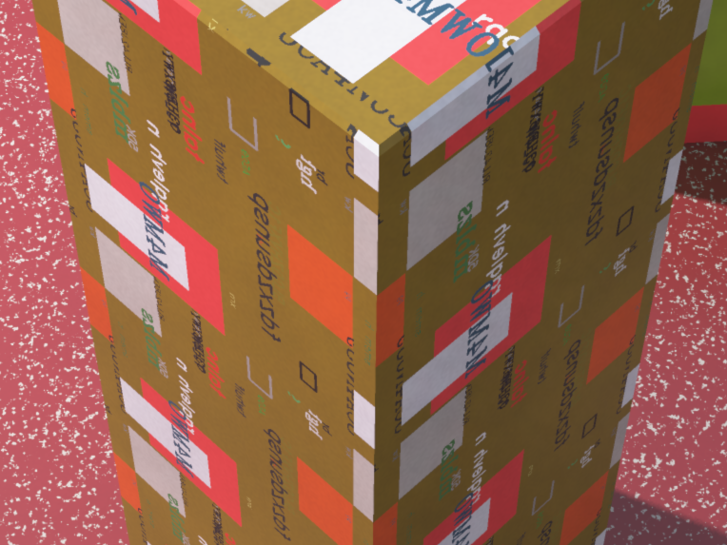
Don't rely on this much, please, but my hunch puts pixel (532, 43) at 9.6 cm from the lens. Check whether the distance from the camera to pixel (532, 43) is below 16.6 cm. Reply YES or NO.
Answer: NO
